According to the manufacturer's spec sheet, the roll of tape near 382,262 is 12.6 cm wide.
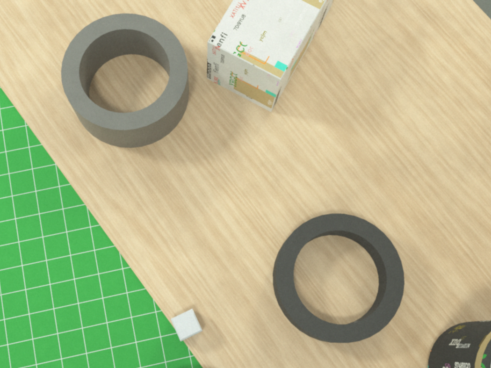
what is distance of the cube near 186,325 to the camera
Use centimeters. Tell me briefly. It's 58.6 cm away.
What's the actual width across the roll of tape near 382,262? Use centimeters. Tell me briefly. No need to estimate: it's 12.6 cm.
